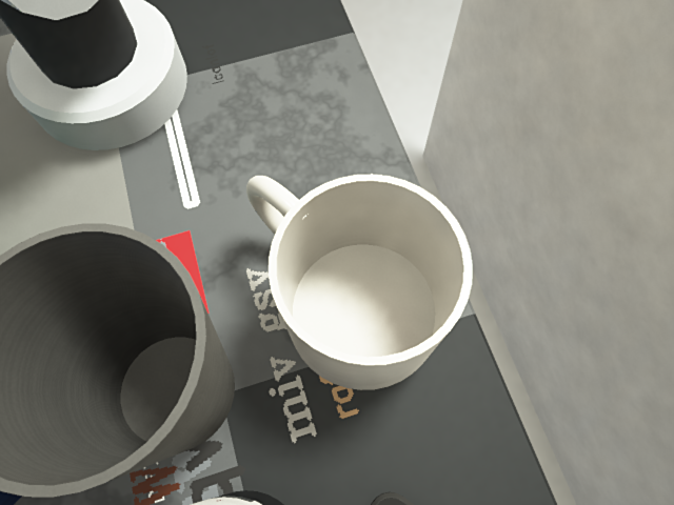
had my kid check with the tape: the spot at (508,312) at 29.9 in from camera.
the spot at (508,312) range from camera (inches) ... 29.9
